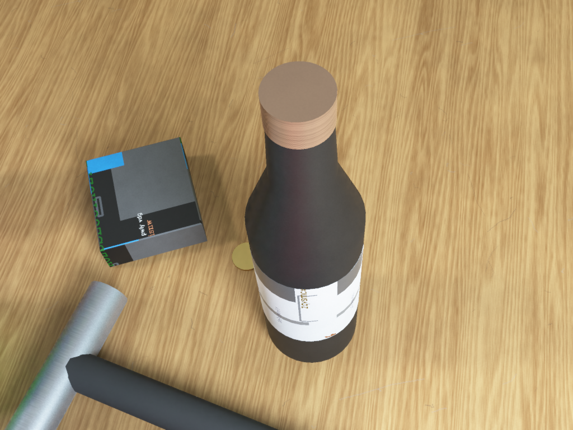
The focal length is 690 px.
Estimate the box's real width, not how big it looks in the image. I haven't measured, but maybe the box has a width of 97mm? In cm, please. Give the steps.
Distance from the camera ≈ 48.4 cm
Edge pixels: (94, 214), (194, 189)
Size in the image = sqrt((194 - 94)^2 + (214 - 189)^2) = 103 px
Actual size = distance from the camera * size in the image / focal length = 48.4 * 103 / 690 = 7.2 cm
